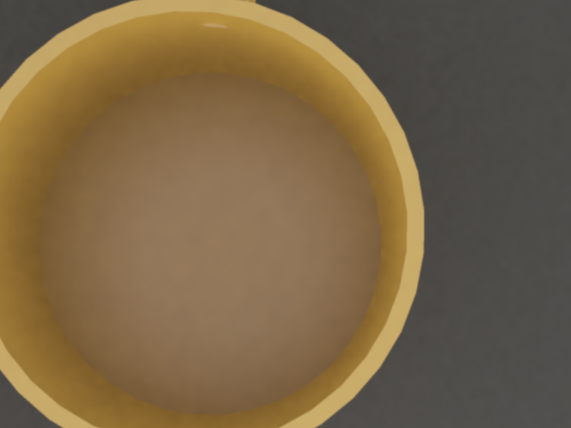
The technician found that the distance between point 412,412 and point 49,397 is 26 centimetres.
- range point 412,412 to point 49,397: 26 centimetres
